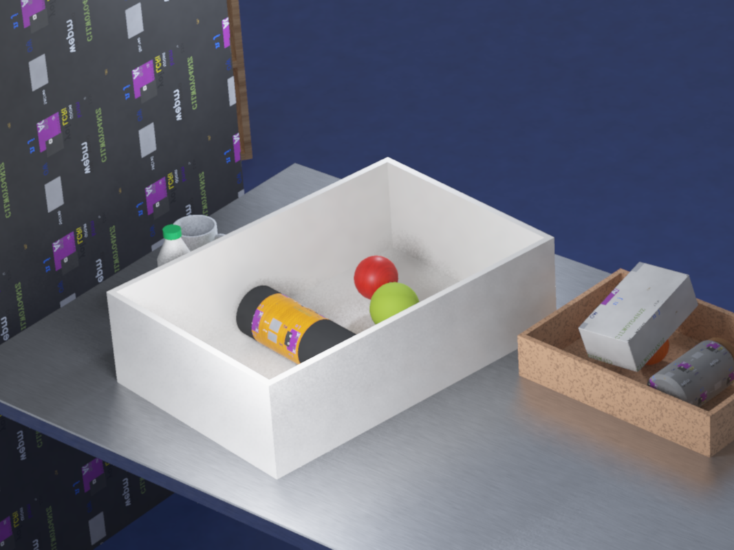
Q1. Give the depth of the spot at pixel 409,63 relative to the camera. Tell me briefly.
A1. 7.22 meters from the camera.

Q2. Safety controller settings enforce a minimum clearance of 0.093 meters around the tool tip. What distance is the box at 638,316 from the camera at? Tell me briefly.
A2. About 4.72 meters from the camera.

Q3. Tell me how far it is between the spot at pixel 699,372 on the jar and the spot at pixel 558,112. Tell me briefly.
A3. 2.36 meters

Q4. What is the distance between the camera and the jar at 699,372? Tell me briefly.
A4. Its depth is about 4.66 meters.

